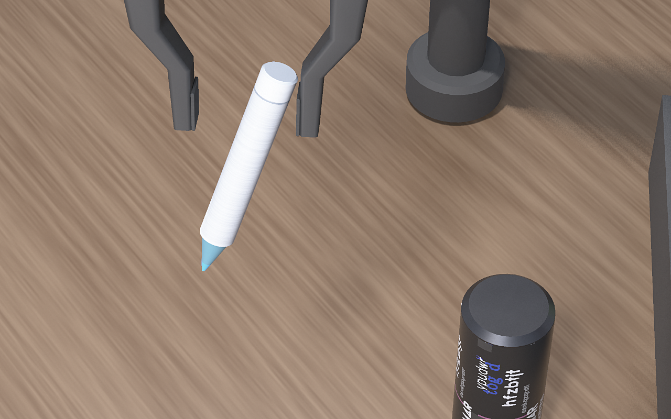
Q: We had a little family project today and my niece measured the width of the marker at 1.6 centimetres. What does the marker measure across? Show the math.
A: Physical size ~ 1.6 cm (as stated)
Answer: 1.6 cm
